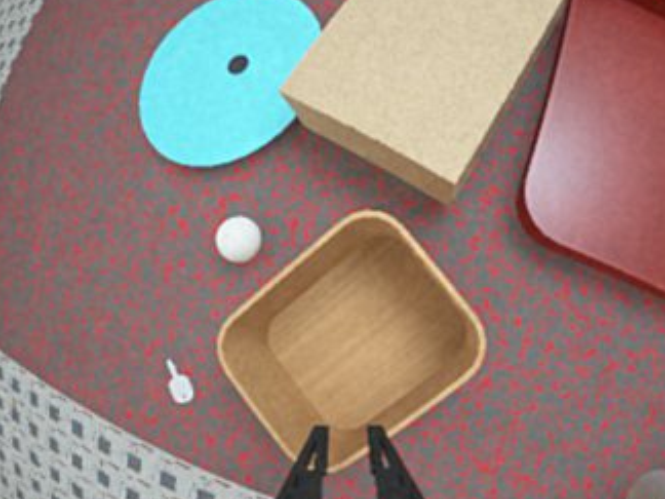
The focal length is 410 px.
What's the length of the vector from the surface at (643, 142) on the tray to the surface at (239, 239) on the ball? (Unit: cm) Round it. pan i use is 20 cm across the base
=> ~38 cm
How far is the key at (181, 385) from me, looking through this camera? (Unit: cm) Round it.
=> ~38 cm
